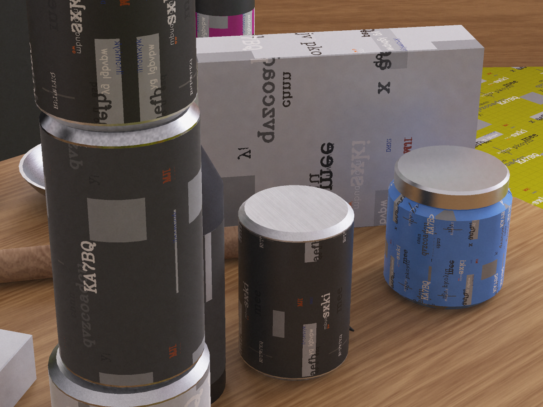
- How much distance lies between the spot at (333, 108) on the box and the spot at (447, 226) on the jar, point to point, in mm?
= 150
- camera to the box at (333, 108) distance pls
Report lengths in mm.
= 909
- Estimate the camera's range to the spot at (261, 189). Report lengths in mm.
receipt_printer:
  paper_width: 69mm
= 930
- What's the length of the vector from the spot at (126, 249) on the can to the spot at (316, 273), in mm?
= 268
